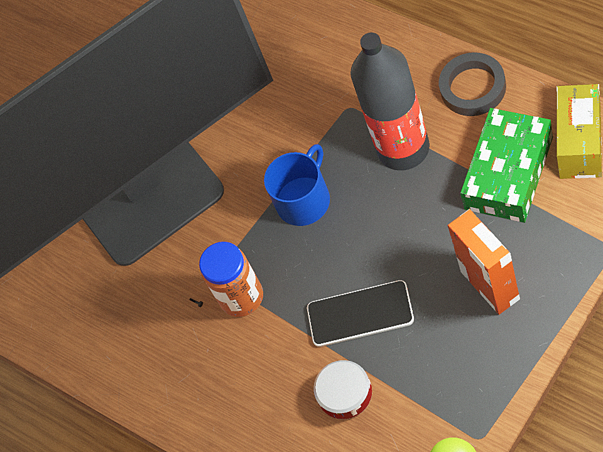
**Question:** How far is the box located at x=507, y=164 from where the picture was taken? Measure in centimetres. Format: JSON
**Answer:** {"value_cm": 240}

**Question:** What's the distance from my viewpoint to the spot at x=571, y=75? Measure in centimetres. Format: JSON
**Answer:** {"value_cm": 338}

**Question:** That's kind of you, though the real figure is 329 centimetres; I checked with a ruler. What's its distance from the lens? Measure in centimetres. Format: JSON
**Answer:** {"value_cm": 329}

